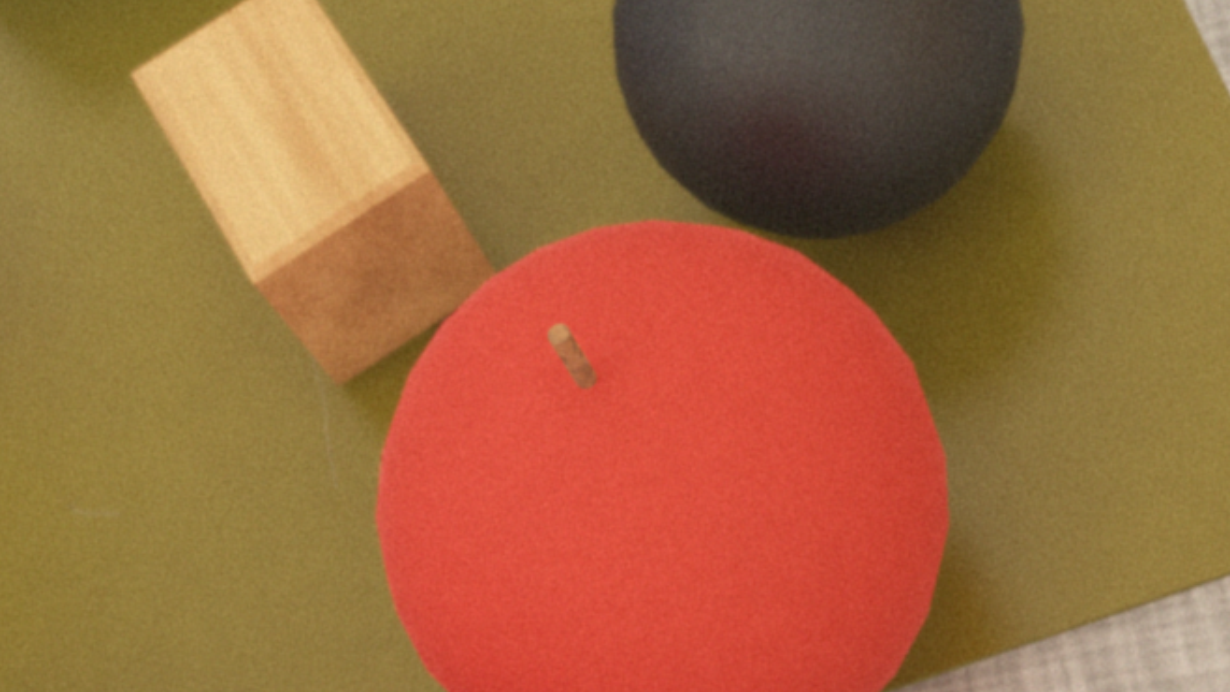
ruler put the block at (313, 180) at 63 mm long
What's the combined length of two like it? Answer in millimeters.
126 mm
